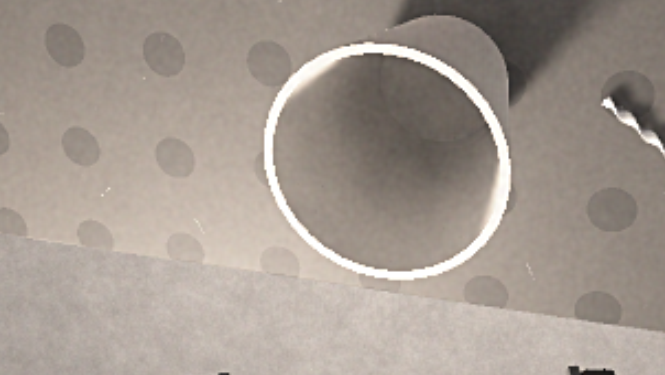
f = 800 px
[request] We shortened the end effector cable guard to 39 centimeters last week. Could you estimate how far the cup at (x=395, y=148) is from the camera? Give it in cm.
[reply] 33.6
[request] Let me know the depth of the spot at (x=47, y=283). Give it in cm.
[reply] 150.2
